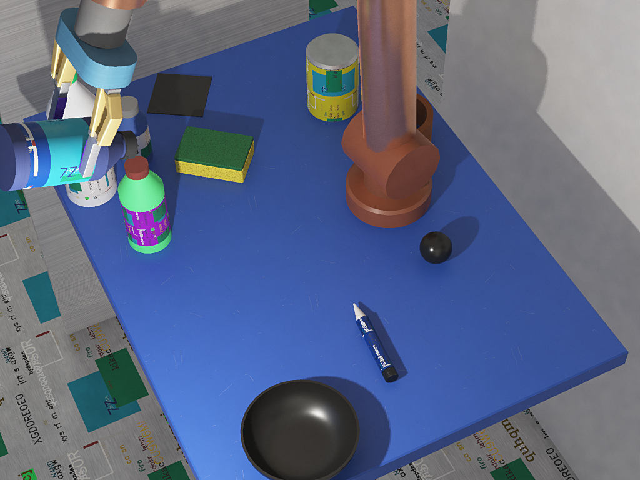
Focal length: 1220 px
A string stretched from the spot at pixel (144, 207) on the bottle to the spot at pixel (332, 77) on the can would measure 33 centimetres.
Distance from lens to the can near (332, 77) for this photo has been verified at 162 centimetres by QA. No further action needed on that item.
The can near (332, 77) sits 162 centimetres from the camera.
